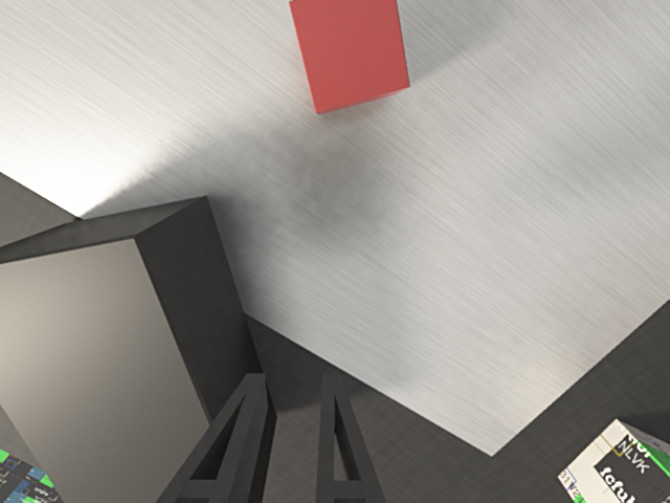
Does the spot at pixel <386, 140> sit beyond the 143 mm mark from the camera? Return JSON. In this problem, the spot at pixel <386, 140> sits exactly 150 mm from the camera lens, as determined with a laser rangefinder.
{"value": true}
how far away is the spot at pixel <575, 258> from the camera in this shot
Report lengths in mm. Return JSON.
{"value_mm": 170}
